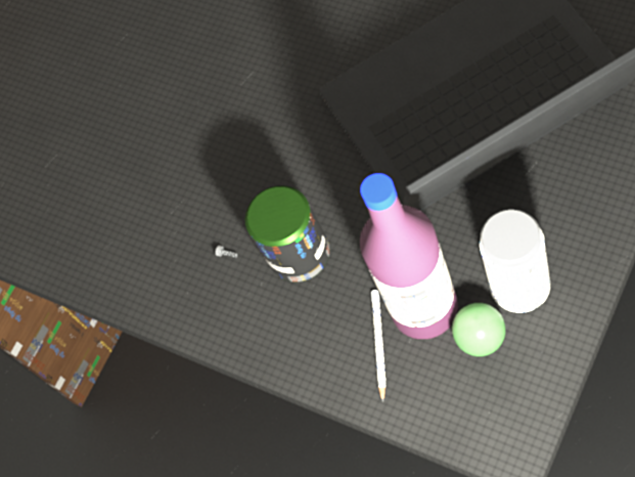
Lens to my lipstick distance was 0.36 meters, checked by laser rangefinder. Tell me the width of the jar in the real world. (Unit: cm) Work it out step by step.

Depth ≈ 130.0 cm
Endpoints: (485, 265), (545, 255)
Size in pixels = √((545 − 485)² + (265 − 255)²) = 61 px
Focal length ≈ 1270 px
Actual size = depth × size in pixels / focal length = 130.0 × 61 / 1270 = 6.2 cm
